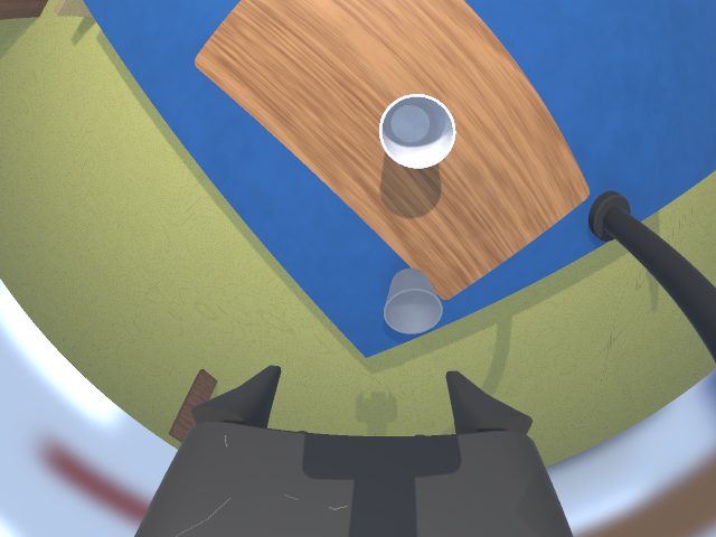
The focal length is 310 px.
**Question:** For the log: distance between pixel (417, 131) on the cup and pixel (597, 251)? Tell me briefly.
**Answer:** 159cm

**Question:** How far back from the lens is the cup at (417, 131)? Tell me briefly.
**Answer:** 39cm, roughly.

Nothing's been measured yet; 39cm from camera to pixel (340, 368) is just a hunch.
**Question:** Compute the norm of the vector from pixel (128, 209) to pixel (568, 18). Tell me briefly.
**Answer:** approx 201cm

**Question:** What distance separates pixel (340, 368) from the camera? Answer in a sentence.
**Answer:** I'd say 196cm.

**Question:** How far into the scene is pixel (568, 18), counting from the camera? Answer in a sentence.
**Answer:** Pixel (568, 18) sits about 27cm away.

